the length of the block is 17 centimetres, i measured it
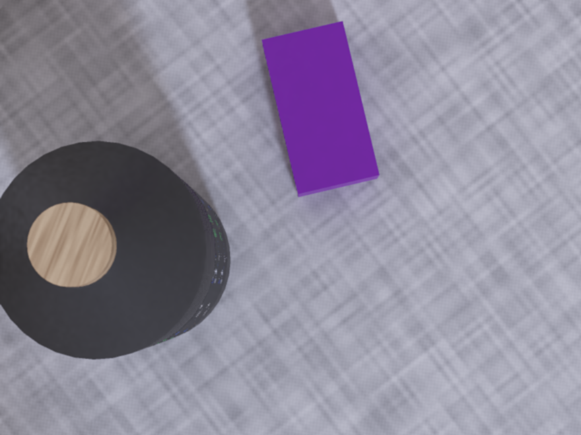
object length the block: 17 centimetres.
